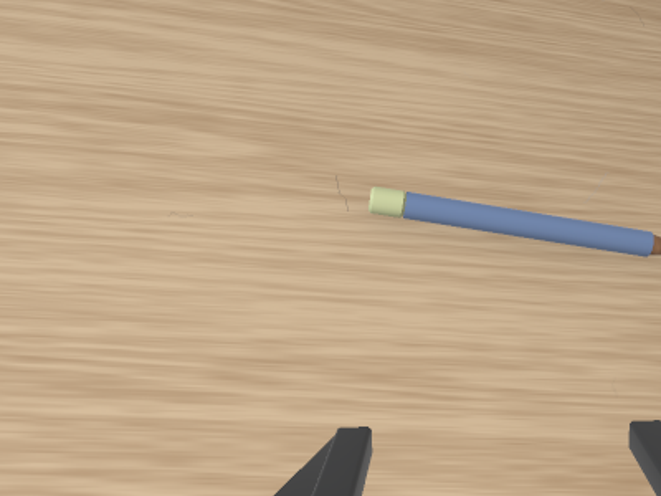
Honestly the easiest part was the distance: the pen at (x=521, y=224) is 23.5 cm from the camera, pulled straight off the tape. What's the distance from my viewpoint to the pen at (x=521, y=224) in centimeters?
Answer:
23.5
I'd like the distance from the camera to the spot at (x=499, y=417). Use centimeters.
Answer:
20.4
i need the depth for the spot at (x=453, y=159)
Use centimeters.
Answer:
26.1
